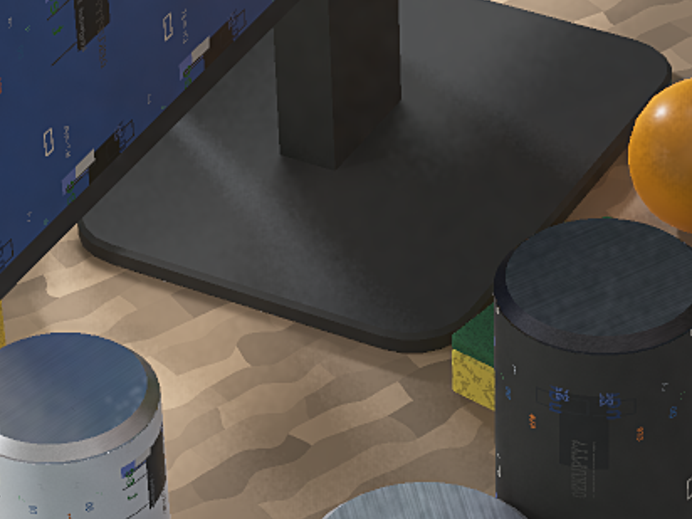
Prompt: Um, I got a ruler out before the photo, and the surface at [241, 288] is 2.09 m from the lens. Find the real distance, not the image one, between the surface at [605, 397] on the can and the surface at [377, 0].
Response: 0.39 m

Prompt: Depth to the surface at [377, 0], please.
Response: 2.16 m

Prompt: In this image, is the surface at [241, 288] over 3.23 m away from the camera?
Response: no

